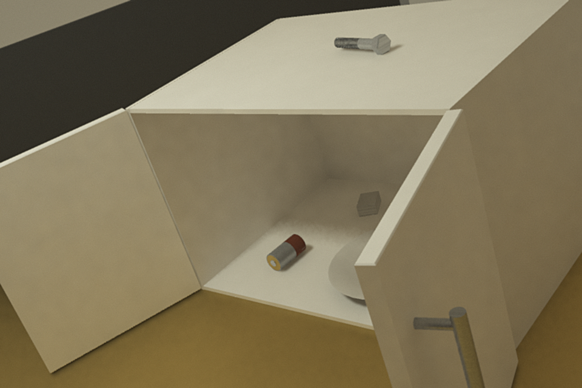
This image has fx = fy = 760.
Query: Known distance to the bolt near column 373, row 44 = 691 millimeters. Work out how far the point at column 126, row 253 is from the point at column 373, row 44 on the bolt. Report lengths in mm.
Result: 352
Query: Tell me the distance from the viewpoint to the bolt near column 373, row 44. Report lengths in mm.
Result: 691
